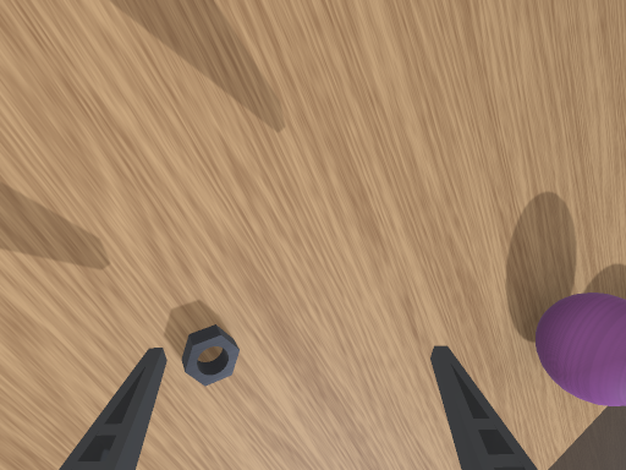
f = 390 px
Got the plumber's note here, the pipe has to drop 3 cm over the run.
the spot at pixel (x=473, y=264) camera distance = 22 cm
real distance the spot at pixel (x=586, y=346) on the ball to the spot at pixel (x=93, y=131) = 26 cm
